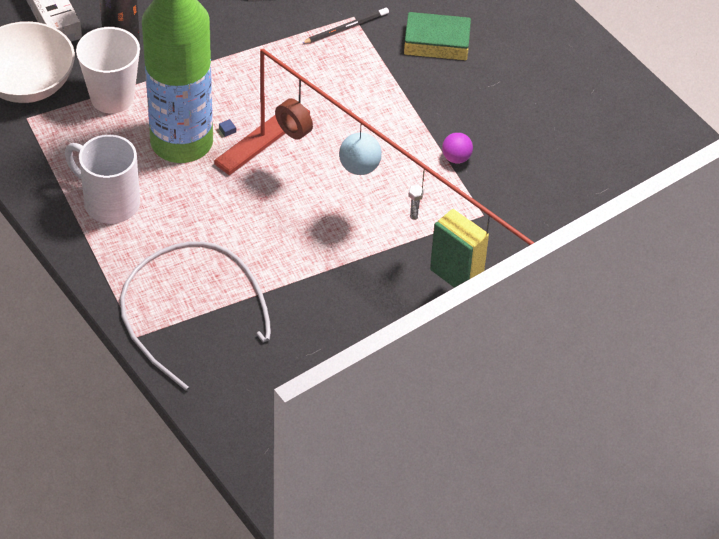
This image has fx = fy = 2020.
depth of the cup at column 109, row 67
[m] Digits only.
2.86
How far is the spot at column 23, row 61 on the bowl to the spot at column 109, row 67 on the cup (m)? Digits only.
0.13
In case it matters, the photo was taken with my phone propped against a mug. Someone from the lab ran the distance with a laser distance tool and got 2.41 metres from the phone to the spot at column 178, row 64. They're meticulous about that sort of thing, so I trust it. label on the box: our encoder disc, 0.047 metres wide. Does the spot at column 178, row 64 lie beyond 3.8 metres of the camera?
no
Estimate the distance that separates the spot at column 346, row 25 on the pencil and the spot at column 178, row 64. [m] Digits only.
0.36
